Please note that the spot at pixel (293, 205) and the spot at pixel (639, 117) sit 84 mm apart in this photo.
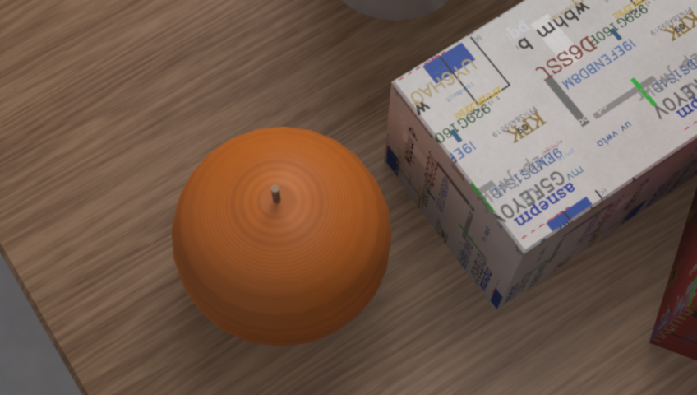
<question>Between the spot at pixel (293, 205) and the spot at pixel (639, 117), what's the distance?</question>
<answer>84 mm.</answer>
